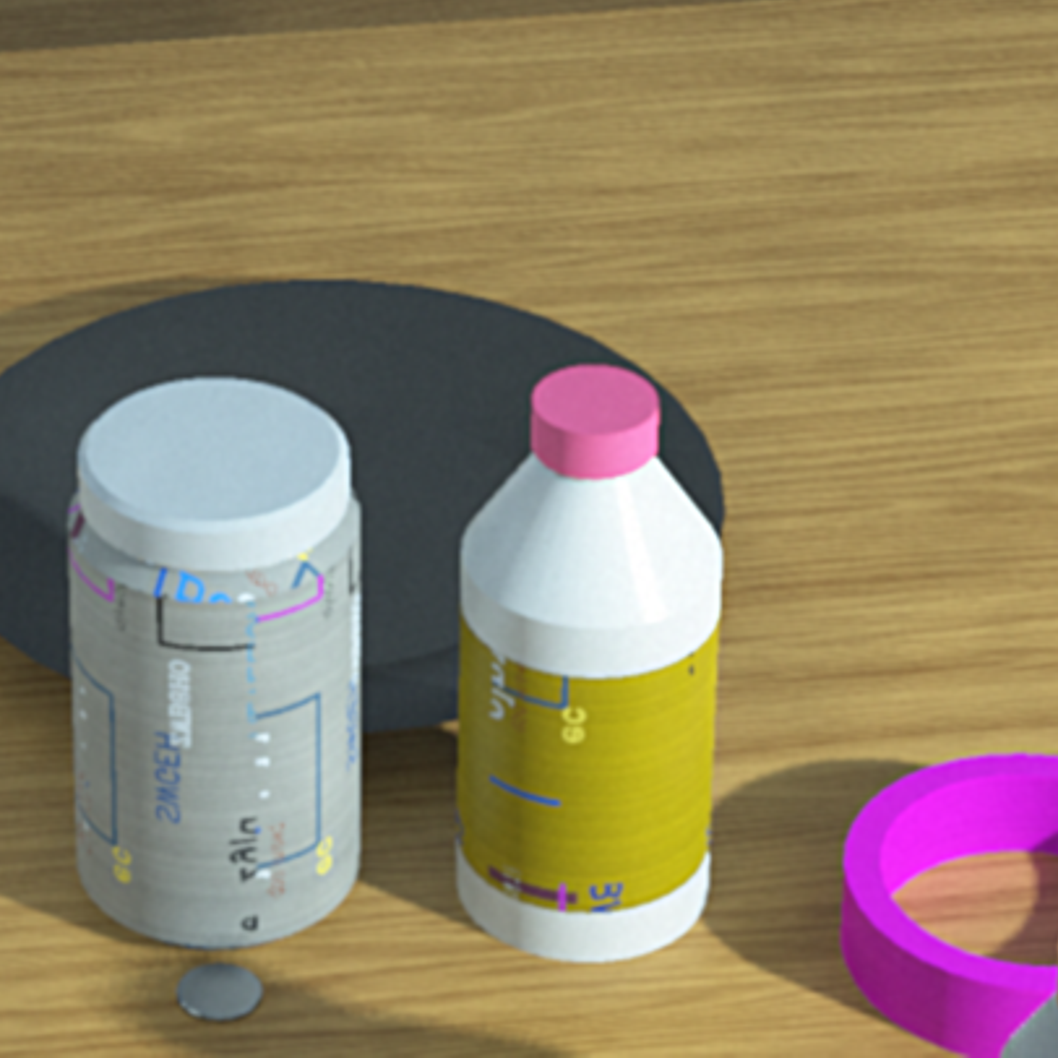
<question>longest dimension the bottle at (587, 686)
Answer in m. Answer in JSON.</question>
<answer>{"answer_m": 0.15}</answer>
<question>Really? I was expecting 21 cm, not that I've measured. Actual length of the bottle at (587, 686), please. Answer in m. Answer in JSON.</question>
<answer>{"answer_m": 0.15}</answer>
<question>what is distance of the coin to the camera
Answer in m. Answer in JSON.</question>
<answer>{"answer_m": 1.46}</answer>
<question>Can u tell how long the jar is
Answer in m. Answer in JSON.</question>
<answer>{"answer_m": 0.14}</answer>
